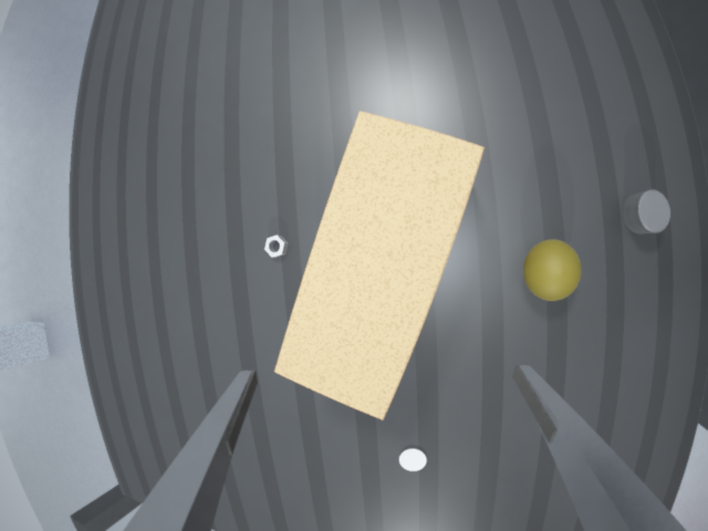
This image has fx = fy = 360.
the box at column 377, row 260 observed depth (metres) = 0.183
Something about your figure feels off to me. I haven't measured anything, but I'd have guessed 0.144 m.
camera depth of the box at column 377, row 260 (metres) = 0.183
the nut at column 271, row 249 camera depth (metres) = 0.294
